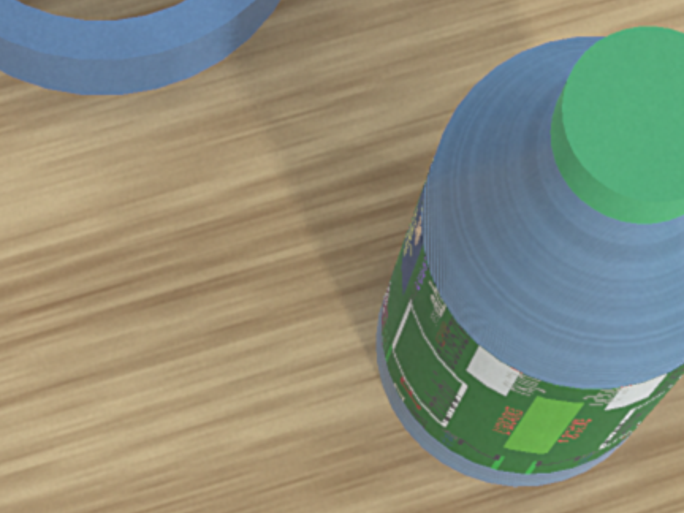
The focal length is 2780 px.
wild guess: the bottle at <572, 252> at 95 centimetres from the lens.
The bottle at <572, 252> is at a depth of 47.1 centimetres.
